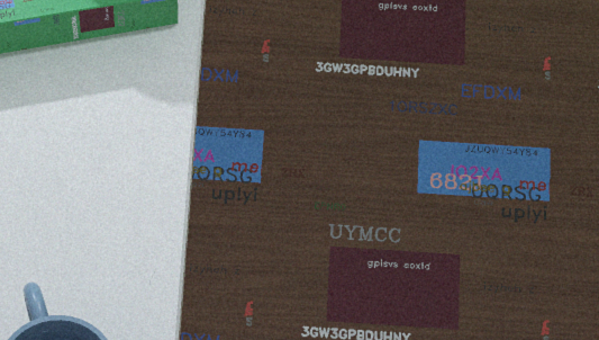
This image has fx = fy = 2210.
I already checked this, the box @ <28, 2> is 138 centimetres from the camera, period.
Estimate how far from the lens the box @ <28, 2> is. 138 centimetres
